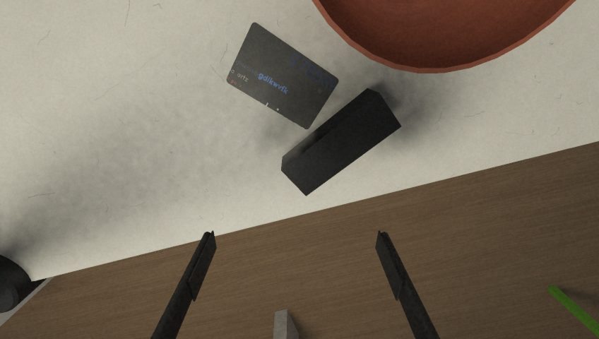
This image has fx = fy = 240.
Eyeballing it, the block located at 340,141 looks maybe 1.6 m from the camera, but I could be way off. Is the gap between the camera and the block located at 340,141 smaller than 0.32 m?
Yep.
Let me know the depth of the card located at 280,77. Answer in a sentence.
The depth of the card located at 280,77 is 0.21 m.
